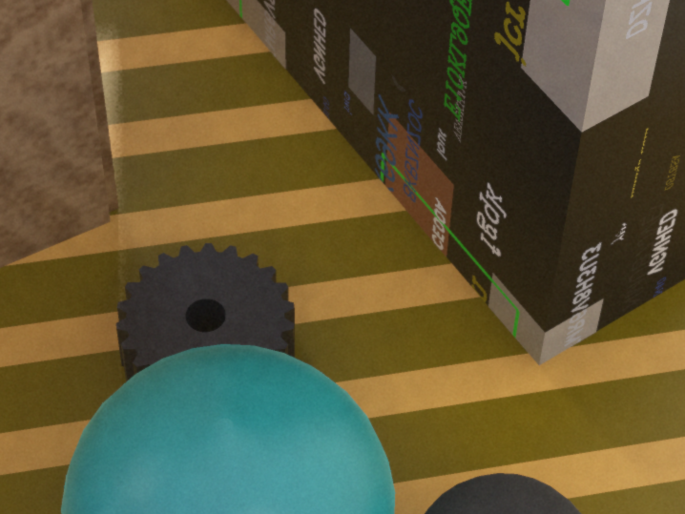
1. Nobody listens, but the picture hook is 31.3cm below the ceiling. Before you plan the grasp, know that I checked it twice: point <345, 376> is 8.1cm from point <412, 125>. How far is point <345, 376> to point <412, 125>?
8.1cm
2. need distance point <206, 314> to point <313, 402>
10.6cm
